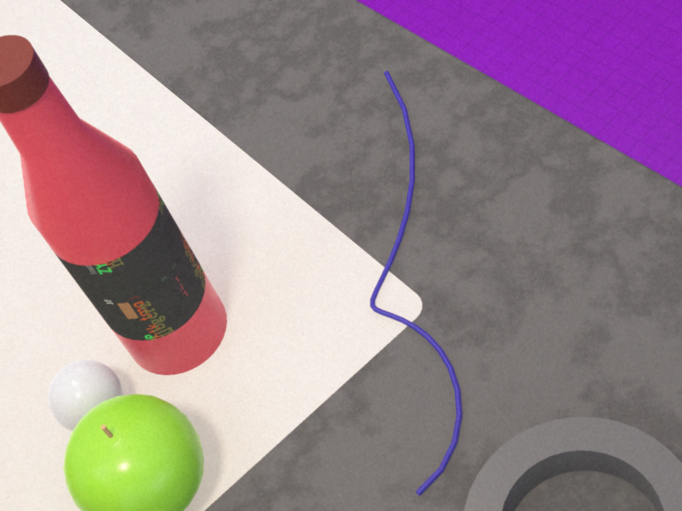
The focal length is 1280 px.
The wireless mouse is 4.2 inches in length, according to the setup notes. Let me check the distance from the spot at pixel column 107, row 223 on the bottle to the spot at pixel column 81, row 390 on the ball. 4.6 inches
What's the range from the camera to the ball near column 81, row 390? 26.7 inches
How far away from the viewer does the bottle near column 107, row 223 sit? 23.7 inches
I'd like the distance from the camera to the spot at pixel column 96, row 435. 24.8 inches
